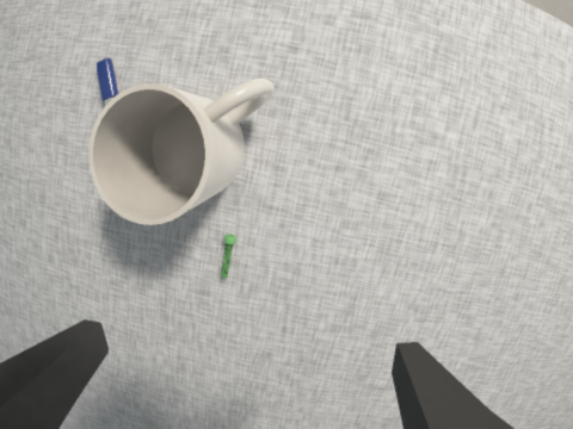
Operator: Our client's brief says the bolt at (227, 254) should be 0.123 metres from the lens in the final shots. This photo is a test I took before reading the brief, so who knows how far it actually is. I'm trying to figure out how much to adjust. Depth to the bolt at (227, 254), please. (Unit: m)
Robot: 0.264 metres.
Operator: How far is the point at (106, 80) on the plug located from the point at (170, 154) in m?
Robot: 0.081 metres.
